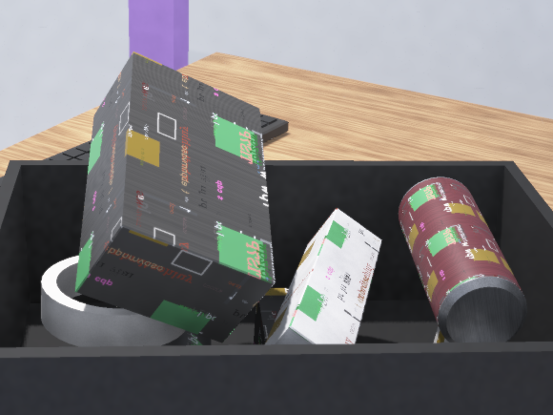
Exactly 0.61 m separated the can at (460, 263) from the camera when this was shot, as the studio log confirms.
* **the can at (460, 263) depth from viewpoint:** 0.61 m
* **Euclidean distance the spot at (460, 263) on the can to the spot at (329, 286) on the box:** 0.083 m
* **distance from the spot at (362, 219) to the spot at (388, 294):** 0.071 m
